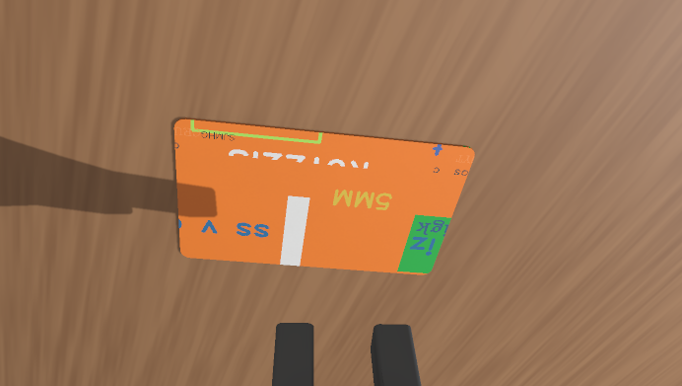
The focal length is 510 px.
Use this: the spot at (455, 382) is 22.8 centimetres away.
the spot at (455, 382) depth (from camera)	22.8 centimetres.
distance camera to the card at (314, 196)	15.8 centimetres.
